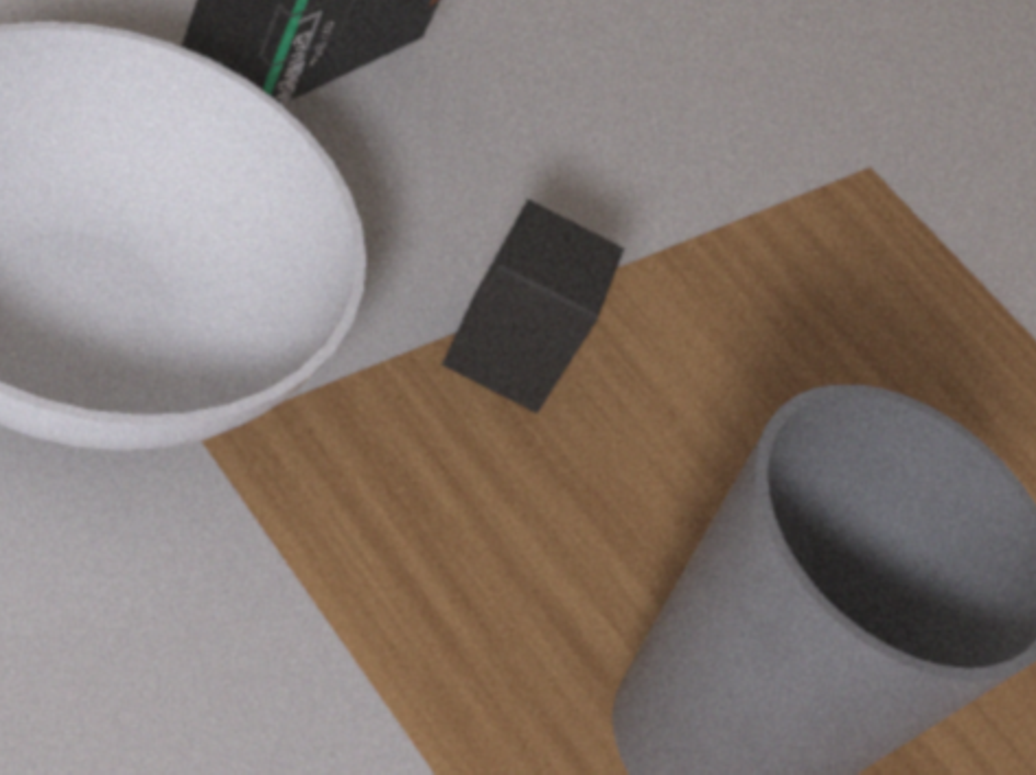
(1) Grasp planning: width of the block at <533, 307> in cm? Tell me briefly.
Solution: Looks like 3.4 cm.
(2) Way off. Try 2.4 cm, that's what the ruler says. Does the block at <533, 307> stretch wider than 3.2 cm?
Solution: No.
